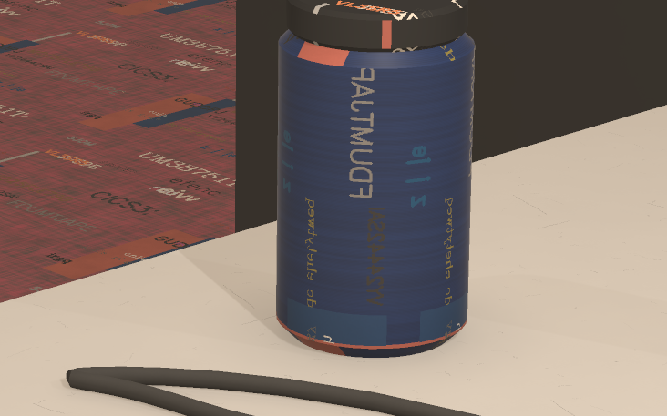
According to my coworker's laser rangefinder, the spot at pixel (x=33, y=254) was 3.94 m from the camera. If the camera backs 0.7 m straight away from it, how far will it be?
4.64 m.

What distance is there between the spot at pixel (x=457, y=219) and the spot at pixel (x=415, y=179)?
0.03 m.

